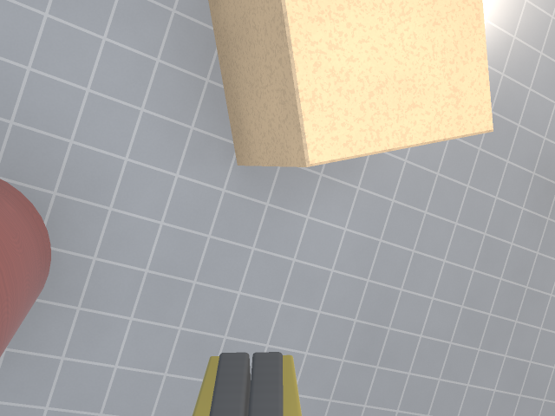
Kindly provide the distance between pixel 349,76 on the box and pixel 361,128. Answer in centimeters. 1.6 centimetres
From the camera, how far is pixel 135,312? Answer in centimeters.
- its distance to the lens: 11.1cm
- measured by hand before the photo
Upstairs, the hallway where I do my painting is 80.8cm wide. 11.1 centimetres
